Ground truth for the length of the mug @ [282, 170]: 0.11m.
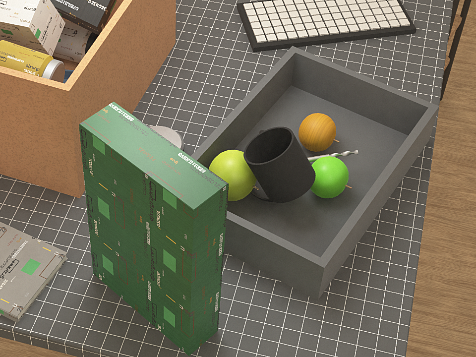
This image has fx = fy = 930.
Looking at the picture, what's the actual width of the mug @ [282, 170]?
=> 0.07m
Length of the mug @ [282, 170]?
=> 0.11m
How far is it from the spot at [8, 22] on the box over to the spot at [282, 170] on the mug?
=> 0.46m
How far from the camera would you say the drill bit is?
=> 1.39m
